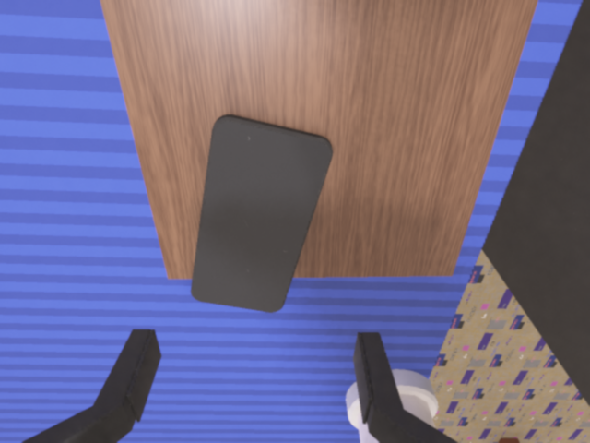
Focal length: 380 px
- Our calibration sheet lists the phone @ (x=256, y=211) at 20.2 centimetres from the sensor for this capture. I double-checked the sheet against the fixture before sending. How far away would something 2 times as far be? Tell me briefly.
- It works out to 40.4 centimetres.
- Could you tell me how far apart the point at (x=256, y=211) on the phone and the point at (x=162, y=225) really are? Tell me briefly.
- The point at (x=256, y=211) on the phone and the point at (x=162, y=225) are 5.5 centimetres apart.
